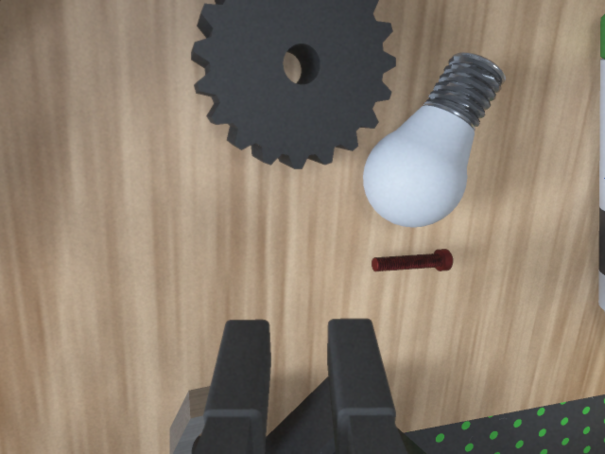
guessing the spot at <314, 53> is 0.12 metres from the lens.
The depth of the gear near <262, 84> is 0.101 metres.
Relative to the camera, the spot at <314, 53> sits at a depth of 0.104 metres.
